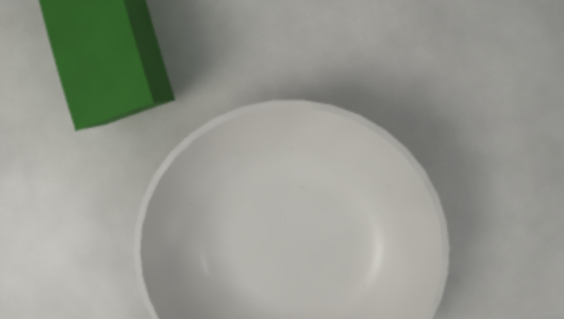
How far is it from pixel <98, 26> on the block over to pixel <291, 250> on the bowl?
roughly 13.8 cm
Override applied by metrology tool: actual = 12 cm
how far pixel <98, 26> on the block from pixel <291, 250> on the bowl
12 cm
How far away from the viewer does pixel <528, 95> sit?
roughly 21.2 cm
